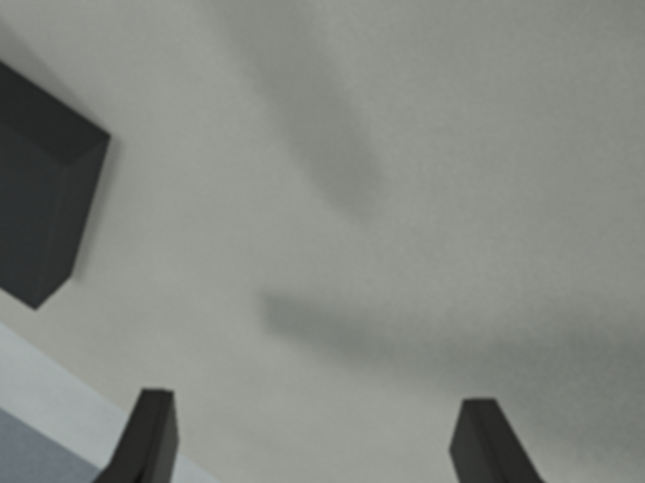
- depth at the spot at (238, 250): 0.16 metres
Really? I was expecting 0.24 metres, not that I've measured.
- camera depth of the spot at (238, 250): 0.16 metres
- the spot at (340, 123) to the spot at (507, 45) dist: 0.036 metres
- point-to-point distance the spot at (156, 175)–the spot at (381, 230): 0.063 metres
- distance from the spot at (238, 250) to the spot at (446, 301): 0.058 metres
